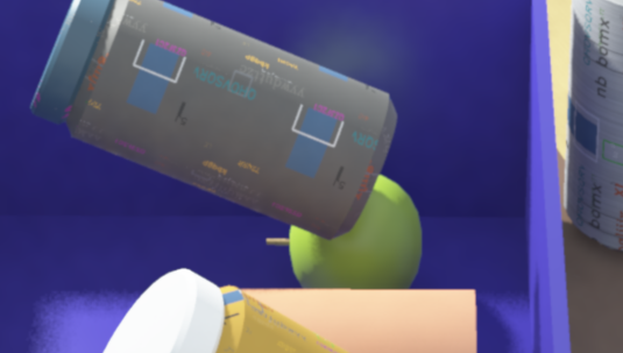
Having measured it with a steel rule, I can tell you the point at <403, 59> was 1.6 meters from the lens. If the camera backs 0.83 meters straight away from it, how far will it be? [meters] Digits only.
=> 2.43
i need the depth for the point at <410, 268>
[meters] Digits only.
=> 1.56
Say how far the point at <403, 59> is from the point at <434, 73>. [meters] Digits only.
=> 0.02
